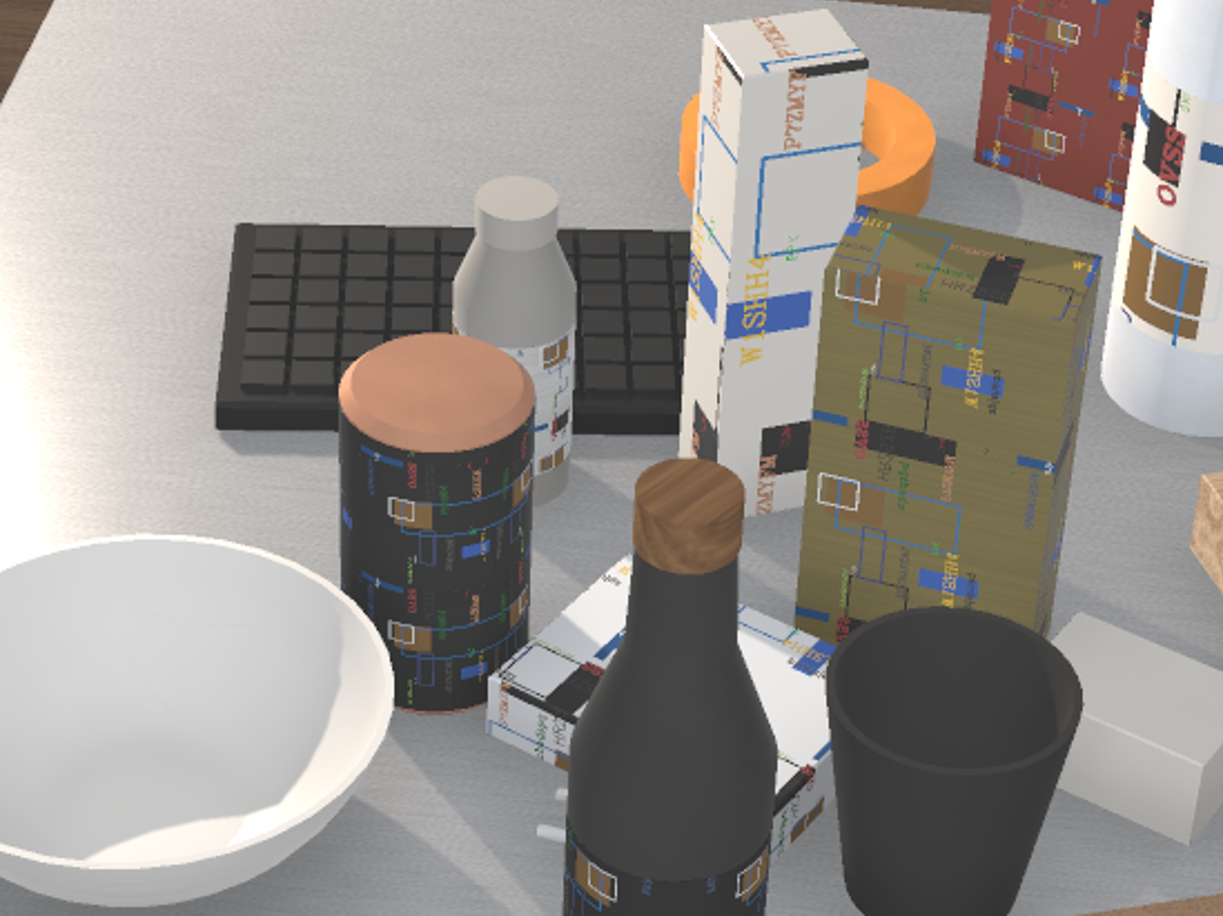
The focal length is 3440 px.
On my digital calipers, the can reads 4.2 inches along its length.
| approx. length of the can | 4.2 inches |
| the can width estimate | 2 inches |
